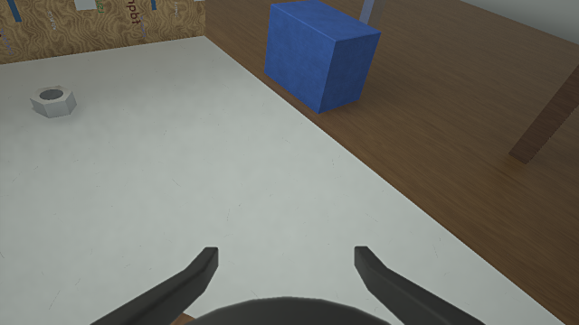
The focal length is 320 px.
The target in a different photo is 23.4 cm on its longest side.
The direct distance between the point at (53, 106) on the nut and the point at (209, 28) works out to 211.4 cm.
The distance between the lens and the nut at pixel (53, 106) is 39 cm.
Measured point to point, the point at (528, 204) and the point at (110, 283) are 163.5 cm apart.
